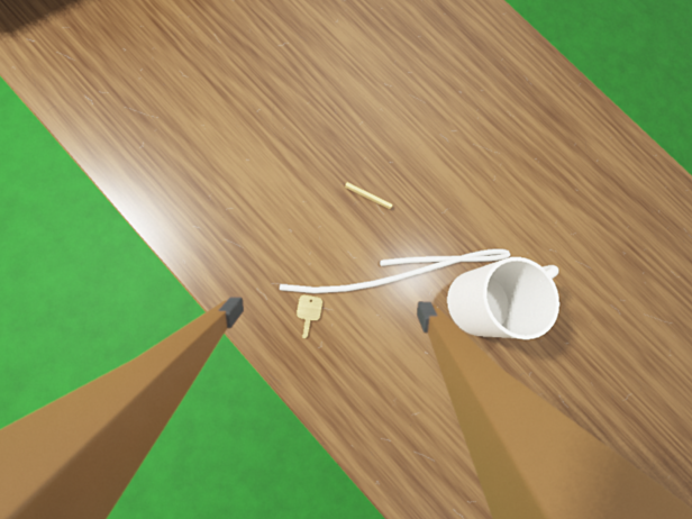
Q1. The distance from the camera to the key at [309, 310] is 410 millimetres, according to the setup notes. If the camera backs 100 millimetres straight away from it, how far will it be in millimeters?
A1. 510 millimetres

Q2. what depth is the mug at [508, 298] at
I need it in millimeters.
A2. 443 millimetres

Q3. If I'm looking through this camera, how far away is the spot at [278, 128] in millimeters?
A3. 464 millimetres

